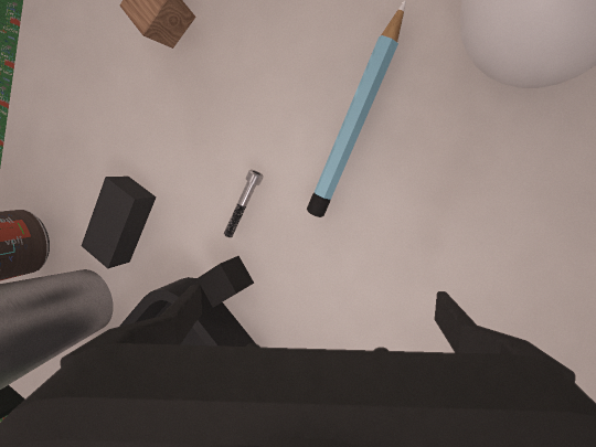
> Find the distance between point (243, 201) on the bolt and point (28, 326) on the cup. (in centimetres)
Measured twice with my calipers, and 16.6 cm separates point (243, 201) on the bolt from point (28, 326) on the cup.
16.6
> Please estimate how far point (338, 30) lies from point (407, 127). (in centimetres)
7.1
